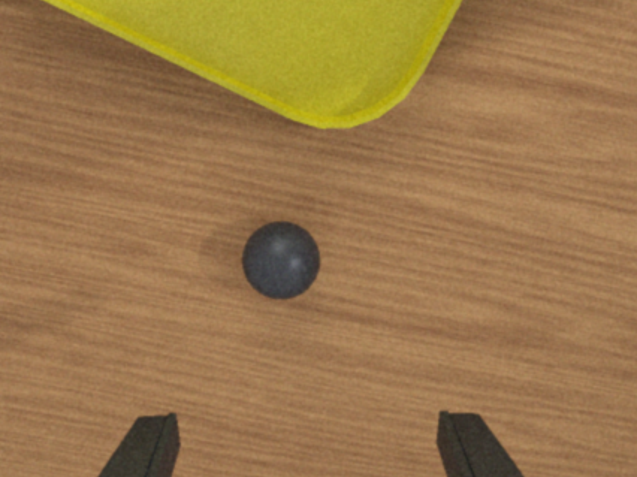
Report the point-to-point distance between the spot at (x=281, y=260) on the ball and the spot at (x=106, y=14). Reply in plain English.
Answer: Roughly 13.9 centimetres in a straight line.
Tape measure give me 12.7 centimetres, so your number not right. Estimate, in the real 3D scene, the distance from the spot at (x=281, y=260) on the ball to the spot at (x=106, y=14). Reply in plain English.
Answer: It comes to 12.7 centimetres.
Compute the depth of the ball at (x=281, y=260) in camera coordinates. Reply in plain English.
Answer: The camera is 22.2 centimetres from the ball at (x=281, y=260).
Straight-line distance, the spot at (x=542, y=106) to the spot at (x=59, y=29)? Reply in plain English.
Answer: Straight line: 21.2 centimetres.
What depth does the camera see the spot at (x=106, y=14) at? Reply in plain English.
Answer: 21.7 centimetres from the camera.
